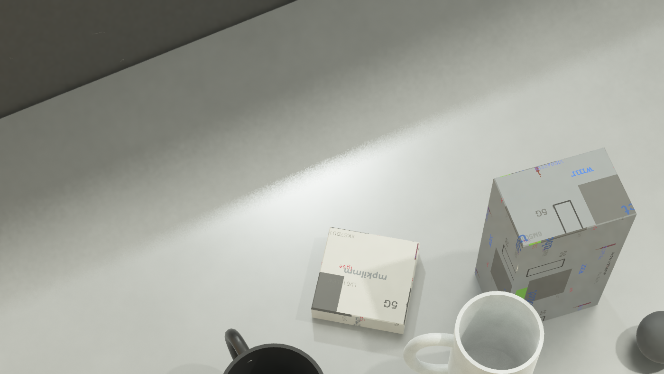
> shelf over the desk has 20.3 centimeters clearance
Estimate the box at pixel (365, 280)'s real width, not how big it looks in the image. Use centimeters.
7.9
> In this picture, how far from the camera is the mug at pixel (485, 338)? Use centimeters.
99.8
